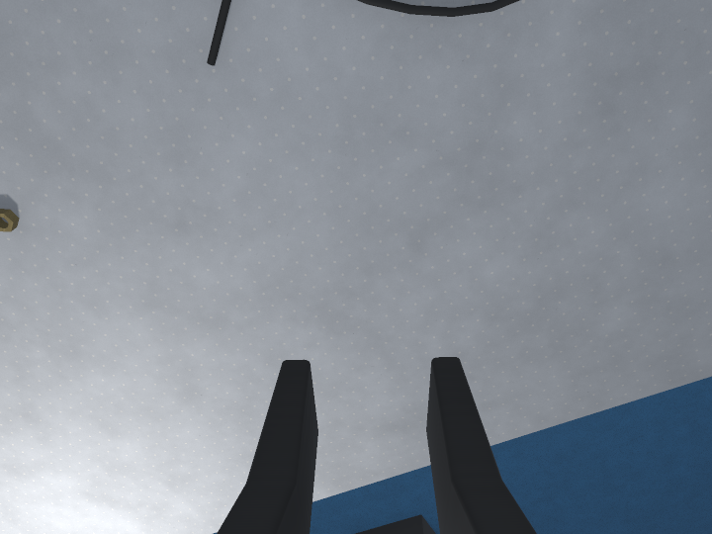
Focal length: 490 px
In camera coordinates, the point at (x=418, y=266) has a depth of 41 cm.
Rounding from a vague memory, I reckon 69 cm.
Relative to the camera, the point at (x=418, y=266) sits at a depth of 41 cm.
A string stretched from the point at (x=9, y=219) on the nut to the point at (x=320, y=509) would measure 167 cm.
